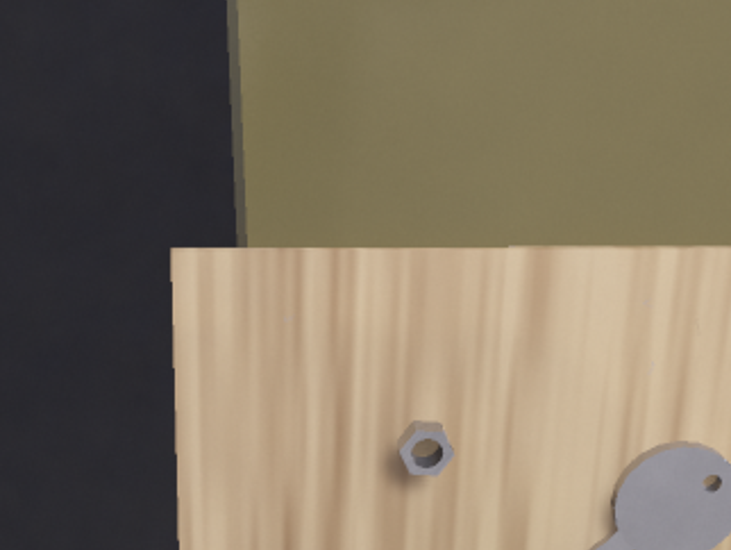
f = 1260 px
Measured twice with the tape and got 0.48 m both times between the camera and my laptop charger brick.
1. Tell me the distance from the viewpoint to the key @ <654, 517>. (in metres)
0.261
